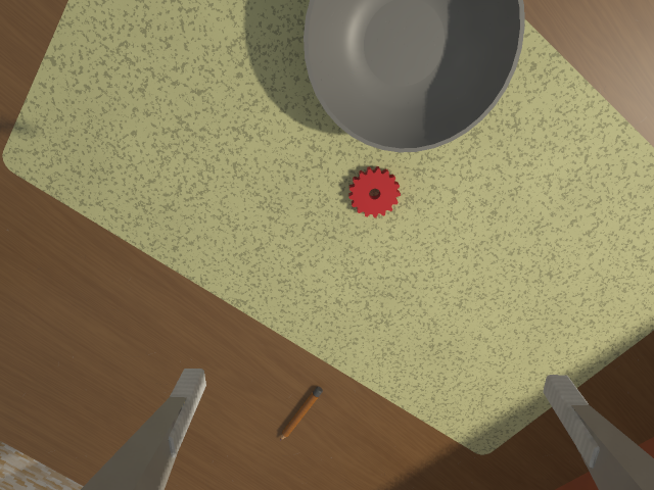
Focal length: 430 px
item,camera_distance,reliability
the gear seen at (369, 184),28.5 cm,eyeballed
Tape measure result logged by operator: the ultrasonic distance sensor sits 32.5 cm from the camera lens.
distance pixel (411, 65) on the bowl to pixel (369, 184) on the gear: 9.6 cm
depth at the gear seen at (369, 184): 35.9 cm
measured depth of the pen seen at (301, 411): 47.1 cm
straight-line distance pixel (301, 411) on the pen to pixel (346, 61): 35.8 cm
